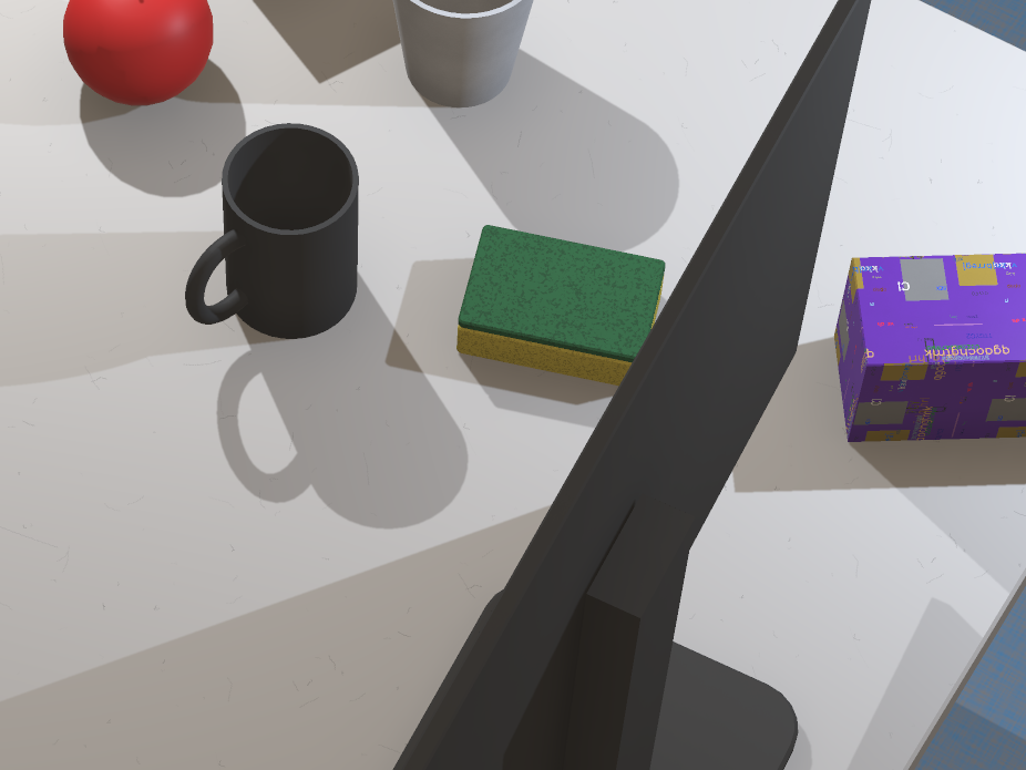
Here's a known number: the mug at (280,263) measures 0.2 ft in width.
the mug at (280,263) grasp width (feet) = 0.2
